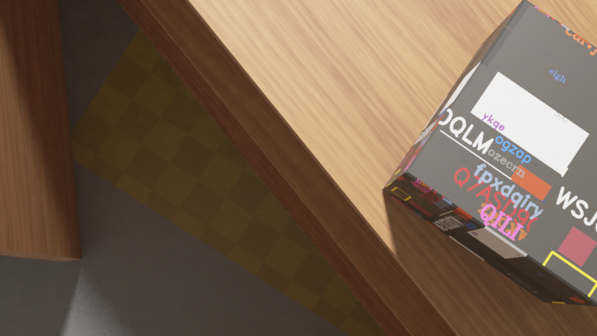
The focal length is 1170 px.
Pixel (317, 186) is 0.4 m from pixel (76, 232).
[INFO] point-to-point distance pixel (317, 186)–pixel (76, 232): 0.4 m
